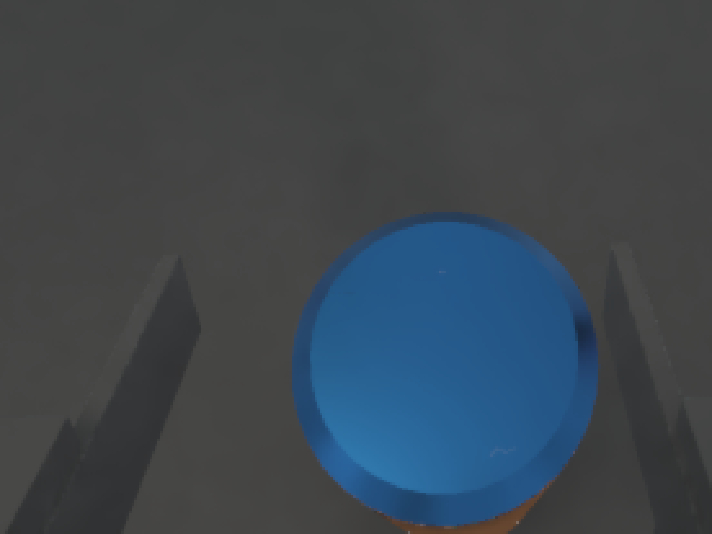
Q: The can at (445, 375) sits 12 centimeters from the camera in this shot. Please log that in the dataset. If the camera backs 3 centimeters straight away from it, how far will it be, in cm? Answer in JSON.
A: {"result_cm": 15}
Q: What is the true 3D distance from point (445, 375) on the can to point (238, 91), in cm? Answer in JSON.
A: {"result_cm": 22.4}
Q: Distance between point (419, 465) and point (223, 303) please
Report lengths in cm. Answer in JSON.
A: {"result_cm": 17.1}
